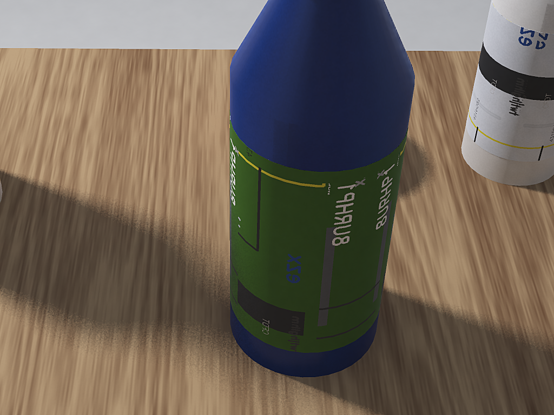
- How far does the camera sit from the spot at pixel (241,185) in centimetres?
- roughly 32.7 cm
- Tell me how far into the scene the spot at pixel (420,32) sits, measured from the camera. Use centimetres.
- roughly 197.5 cm
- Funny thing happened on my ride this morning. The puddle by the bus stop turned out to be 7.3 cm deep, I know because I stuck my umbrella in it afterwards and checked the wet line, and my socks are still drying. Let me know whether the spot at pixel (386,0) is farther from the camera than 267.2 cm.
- no
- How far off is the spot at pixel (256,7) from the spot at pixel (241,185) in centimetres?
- roughly 174.8 cm
